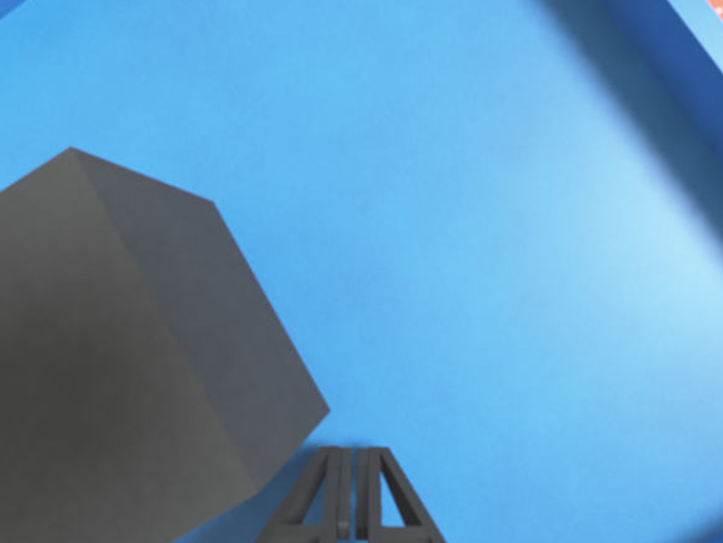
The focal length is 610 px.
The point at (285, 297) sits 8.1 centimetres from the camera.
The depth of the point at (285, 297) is 8.1 centimetres.
